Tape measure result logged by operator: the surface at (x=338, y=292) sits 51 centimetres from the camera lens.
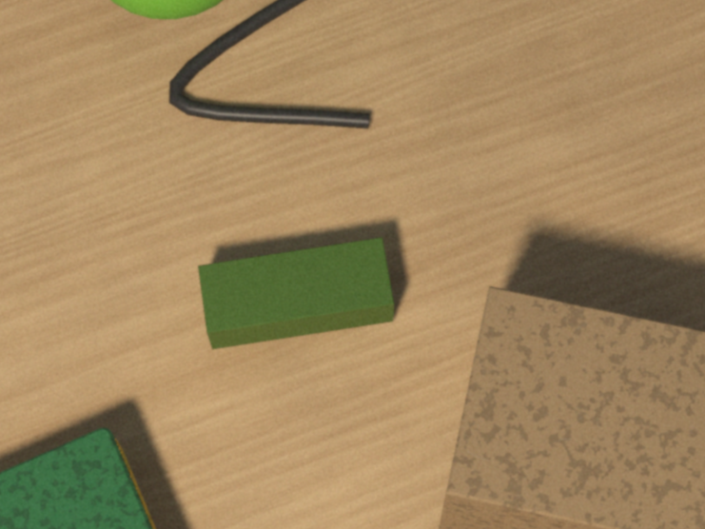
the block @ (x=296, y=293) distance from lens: 51 centimetres
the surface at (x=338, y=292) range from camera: 51 centimetres
